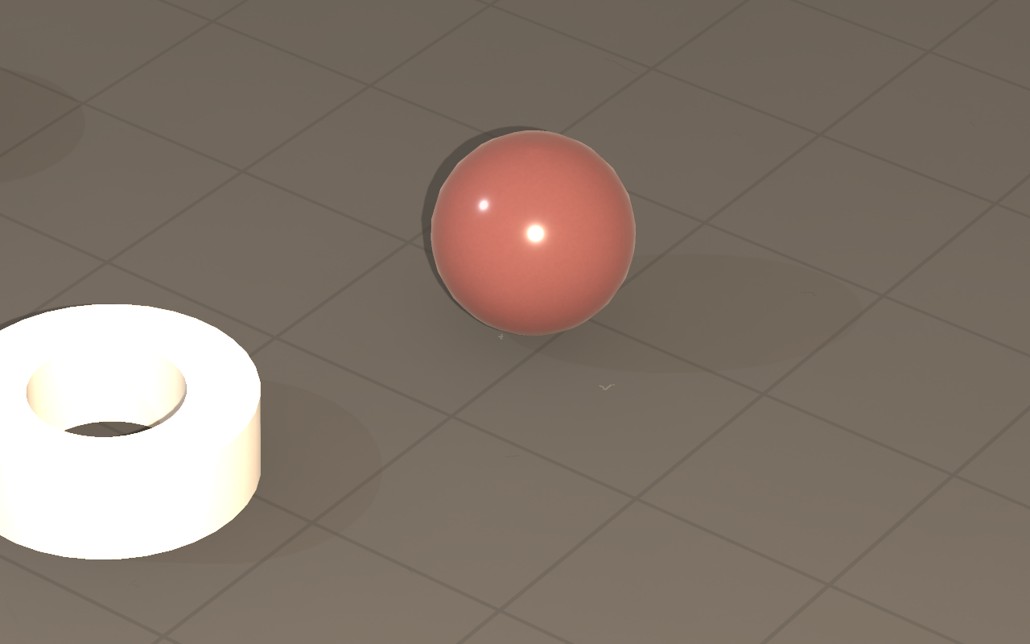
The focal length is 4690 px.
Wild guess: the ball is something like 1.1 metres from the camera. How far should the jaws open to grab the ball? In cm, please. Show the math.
Depth ≈ 97.1 cm
Endpoints: (431, 233), (635, 233)
Span in the image = 635 - 431 = 204 px
Physical span = depth · span in the image / focal length = 97.1 · 204 / 4690 = 4.2 cm
